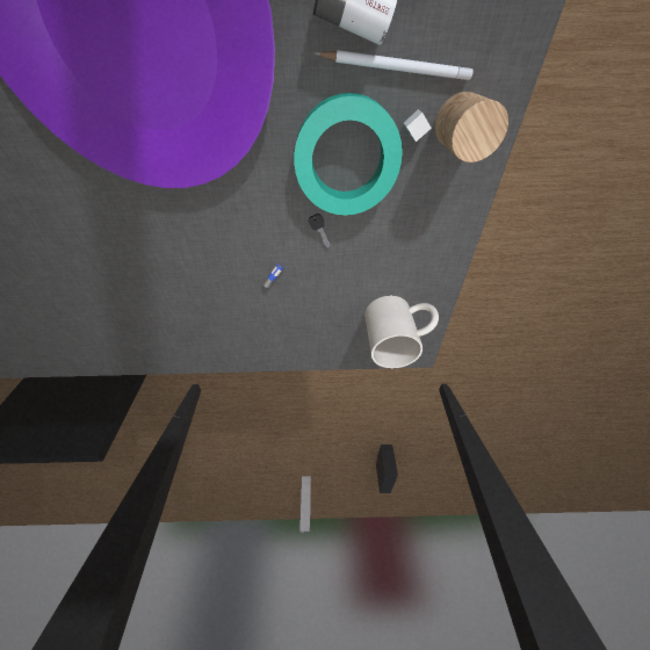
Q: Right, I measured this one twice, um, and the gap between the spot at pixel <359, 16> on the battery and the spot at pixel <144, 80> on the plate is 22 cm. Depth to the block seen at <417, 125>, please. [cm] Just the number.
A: 32.7
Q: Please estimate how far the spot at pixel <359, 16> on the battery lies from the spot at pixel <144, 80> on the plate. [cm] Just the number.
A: 22
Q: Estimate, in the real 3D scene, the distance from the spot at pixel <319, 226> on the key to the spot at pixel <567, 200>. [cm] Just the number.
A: 131.2
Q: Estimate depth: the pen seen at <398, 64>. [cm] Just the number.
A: 30
